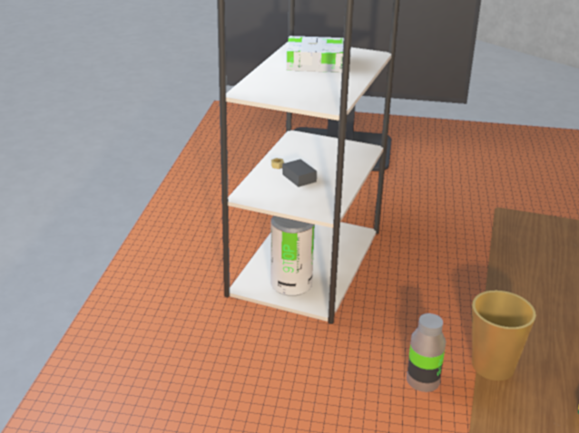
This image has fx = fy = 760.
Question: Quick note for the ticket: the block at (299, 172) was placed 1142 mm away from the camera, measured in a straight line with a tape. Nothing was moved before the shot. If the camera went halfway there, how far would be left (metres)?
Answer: 0.571 m.

